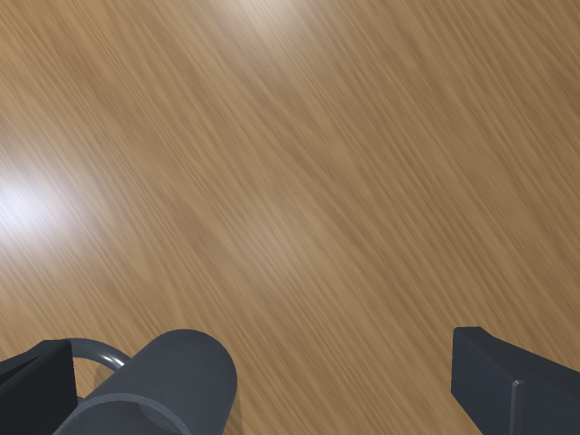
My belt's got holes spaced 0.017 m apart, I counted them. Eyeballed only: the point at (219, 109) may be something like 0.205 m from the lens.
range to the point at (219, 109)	0.207 m
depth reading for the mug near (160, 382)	0.144 m
